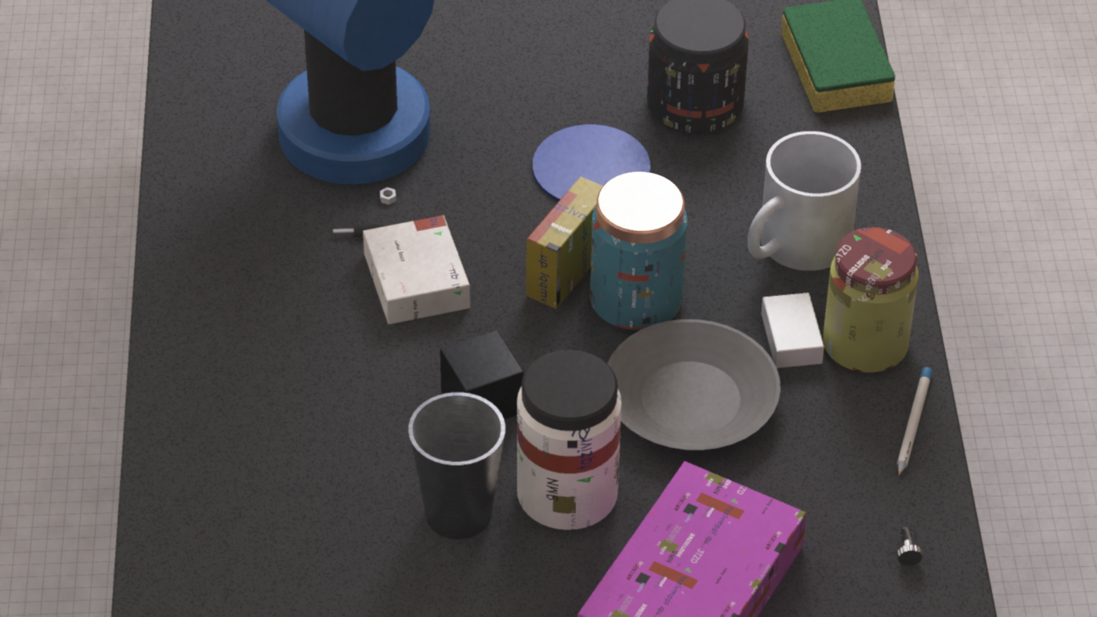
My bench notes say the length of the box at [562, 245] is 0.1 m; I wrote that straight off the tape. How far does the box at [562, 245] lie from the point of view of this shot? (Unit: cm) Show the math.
Actual size = 10.0 cm, as given
Edges: (550, 305), (568, 190)
Size in pixels = √((568 − 550)² + (305 − 190)²) = 116 px
Focal length ≈ 2950 px
Depth = focal length × actual size ÷ size in pixels = 2950 × 10.0 ÷ 116 = 254.3 cm
